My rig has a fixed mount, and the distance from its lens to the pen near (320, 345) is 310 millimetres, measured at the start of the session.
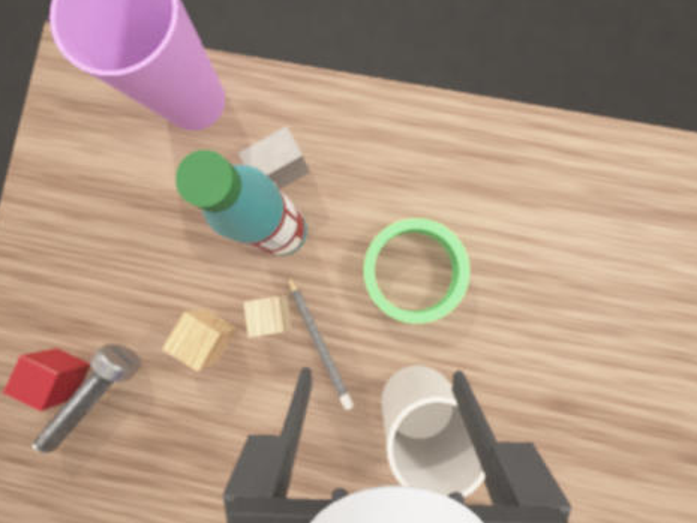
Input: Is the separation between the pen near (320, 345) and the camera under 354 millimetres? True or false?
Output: true
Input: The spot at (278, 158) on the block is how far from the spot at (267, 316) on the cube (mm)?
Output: 141 millimetres
